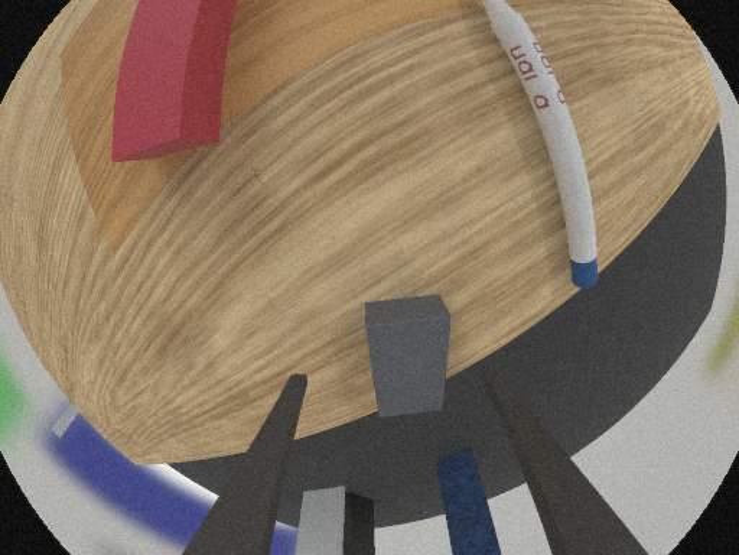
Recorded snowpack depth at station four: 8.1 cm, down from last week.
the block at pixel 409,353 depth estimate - 9.2 cm.
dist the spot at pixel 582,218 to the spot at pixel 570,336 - 169.9 cm.
